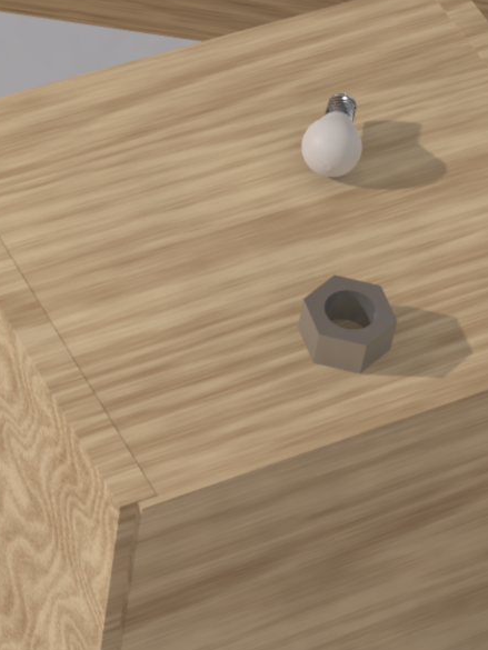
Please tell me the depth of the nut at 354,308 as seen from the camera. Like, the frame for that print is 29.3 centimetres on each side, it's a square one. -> about 109.2 centimetres
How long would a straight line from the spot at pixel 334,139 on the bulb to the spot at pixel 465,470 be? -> about 14.3 centimetres
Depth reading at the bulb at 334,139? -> about 113.1 centimetres
